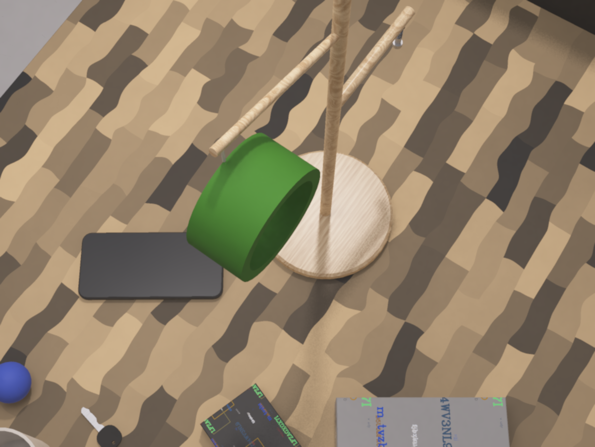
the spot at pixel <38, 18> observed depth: 219.4 cm
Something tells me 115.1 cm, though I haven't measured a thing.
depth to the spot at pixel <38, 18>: 219.4 cm
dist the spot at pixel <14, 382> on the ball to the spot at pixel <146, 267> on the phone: 18.3 cm
